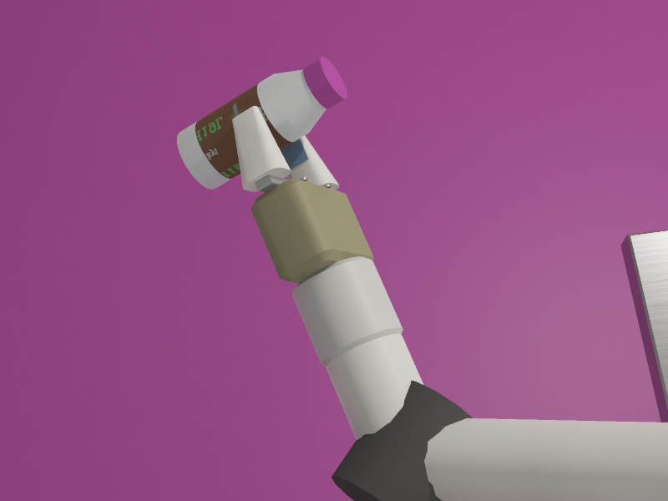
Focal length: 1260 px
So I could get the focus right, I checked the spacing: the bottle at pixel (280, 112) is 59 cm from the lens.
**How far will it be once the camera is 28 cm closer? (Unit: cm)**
31 cm

